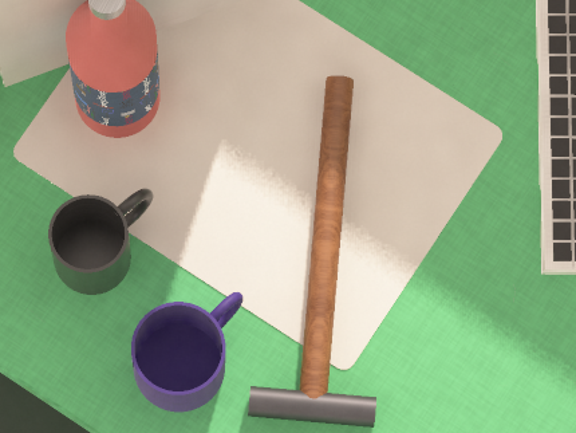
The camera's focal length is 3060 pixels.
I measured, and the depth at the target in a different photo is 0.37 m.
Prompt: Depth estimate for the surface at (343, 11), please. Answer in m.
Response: About 2.76 m.

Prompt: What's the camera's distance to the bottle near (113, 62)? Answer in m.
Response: About 2.53 m.

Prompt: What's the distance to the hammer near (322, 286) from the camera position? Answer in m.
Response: About 2.67 m.

